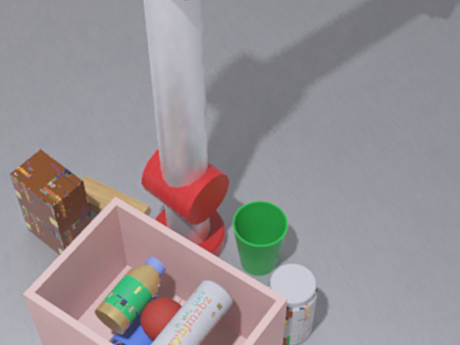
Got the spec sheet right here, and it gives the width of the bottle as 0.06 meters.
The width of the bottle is 0.06 meters.
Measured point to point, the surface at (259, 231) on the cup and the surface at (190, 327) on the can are 0.35 meters apart.
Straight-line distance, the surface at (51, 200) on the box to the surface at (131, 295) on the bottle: 0.25 meters.
